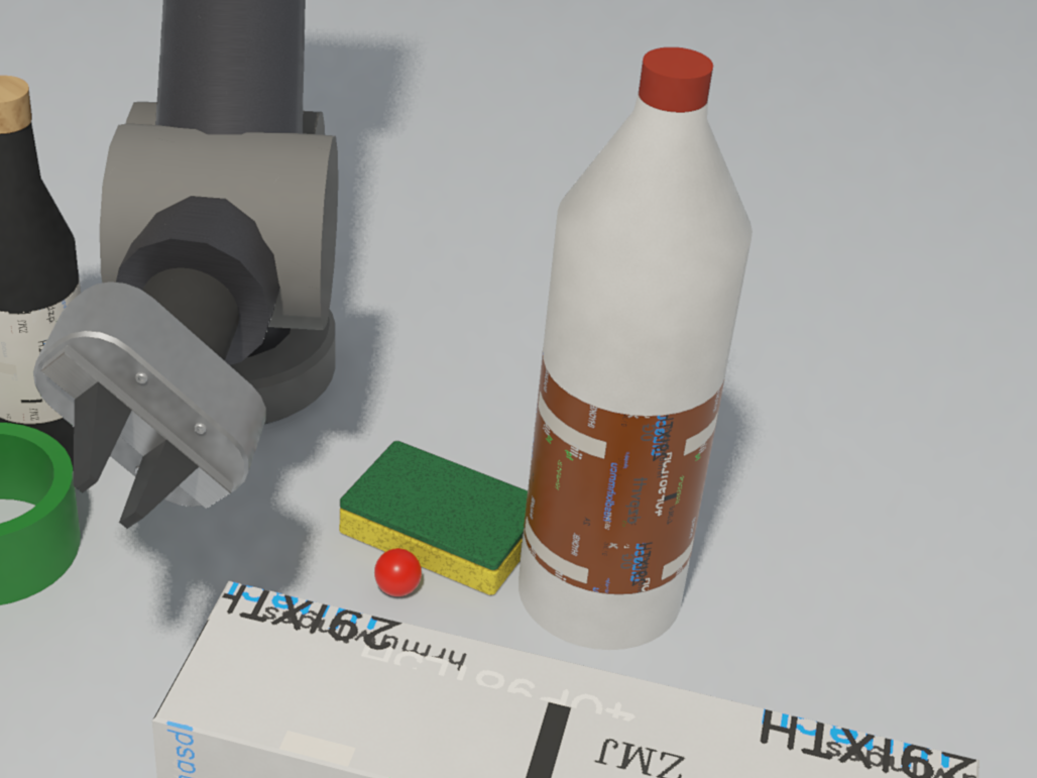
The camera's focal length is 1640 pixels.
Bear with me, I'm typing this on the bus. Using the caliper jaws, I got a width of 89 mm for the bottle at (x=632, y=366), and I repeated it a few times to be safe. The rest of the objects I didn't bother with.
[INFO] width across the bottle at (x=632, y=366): 89 mm.
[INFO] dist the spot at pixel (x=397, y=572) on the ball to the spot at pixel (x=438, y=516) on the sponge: 49 mm.
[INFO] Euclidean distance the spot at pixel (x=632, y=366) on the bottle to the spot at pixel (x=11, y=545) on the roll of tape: 348 mm.
